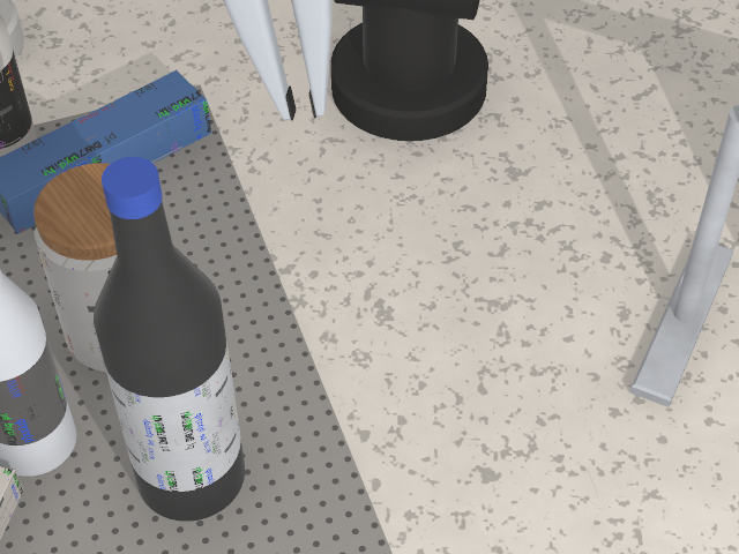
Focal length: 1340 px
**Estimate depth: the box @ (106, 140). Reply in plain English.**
About 109.5 centimetres from the camera.

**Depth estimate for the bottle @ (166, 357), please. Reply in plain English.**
77.3 centimetres from the camera.

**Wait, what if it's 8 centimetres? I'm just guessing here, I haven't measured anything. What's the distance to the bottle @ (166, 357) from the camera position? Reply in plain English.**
77.3 centimetres or so.

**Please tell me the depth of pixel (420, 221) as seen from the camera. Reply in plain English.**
Roughly 109.4 centimetres from the viewpoint.

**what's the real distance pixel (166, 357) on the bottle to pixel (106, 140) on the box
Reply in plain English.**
It's about 37.2 centimetres.

